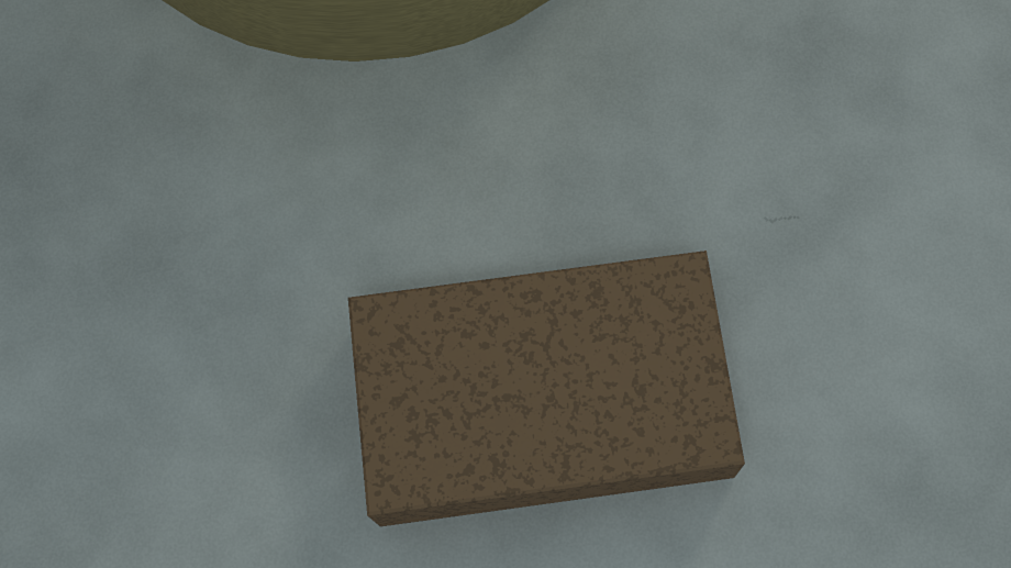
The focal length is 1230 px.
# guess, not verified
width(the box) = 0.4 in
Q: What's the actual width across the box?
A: 2.4 in.
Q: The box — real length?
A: 3.8 in.
